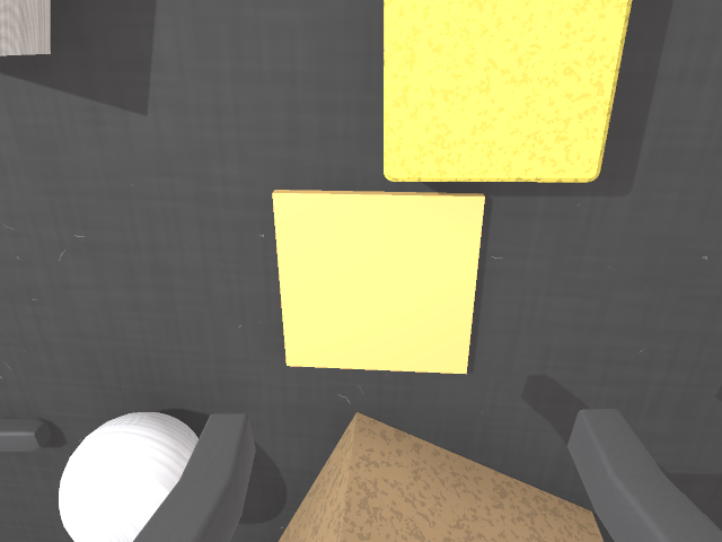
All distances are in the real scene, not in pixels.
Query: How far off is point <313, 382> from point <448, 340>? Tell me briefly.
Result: 72 millimeters
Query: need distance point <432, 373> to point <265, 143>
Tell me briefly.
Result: 132 millimeters
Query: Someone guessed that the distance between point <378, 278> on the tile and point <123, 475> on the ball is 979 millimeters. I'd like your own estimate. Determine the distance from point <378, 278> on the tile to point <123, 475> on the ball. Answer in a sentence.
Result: It's about 140 millimeters.
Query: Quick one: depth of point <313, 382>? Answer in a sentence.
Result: Point <313, 382> sits about 250 millimeters away.
